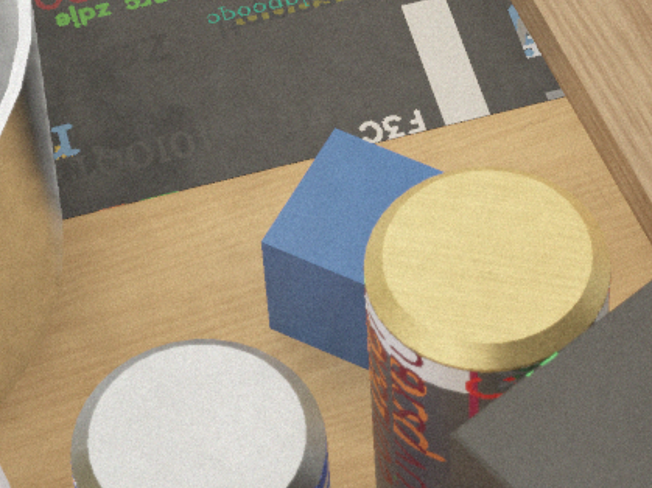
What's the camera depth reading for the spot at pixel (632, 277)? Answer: 33 inches
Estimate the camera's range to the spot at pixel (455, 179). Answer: 27 inches
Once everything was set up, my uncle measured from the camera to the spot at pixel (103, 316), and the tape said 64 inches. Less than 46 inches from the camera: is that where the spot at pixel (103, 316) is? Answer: no
